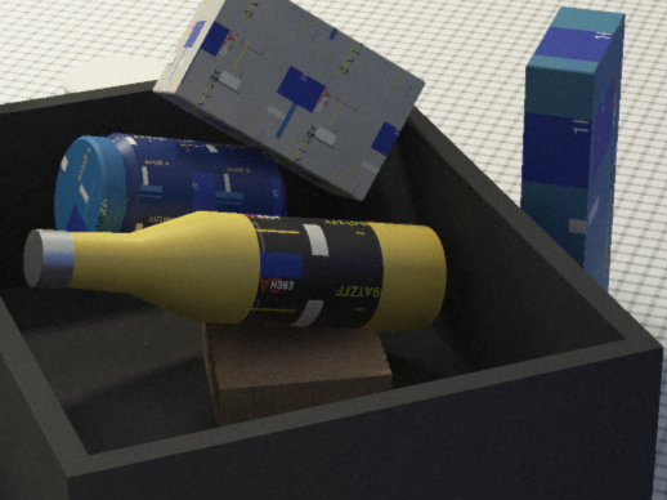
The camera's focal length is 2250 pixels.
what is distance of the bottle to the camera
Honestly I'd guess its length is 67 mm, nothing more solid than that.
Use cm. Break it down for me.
Actual size ≈ 23.5 cm
Edges: (25, 256), (445, 281)
Size in the image = √((445 - 25)² + (281 - 256)²) = 421 px
Depth = focal length × actual size / size in the image = 2250 × 23.5 / 421 = 125.6 cm
